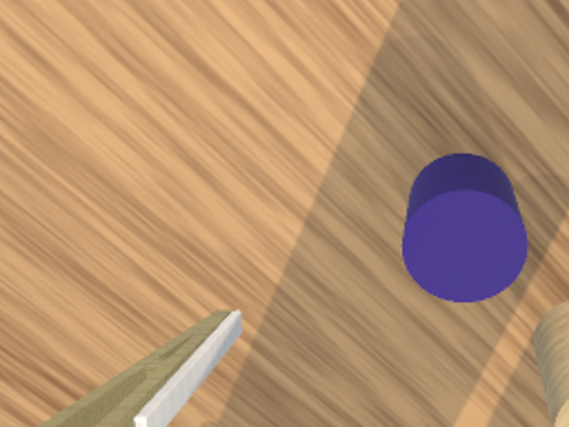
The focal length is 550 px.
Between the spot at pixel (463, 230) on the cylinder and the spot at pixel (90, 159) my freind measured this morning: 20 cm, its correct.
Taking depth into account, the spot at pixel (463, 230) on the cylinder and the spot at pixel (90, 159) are 20 cm apart.
